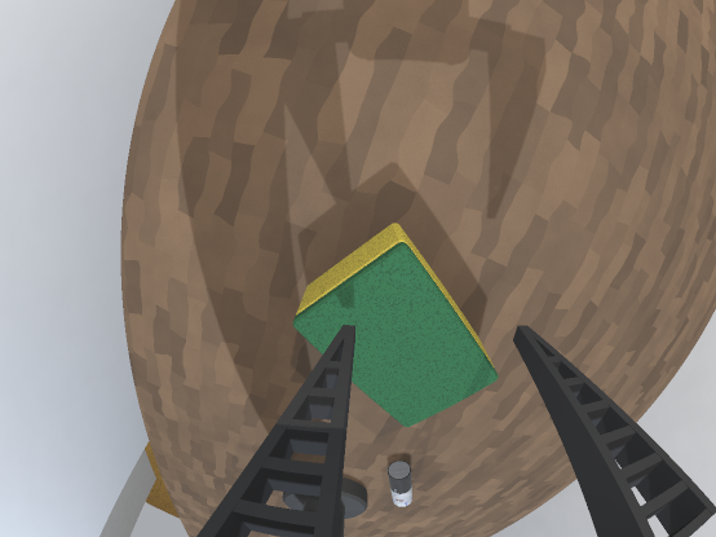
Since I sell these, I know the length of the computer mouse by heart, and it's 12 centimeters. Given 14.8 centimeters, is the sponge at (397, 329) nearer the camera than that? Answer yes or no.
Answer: yes
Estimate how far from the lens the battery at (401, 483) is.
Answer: 21.4 centimeters
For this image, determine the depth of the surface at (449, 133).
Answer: 13.1 centimeters
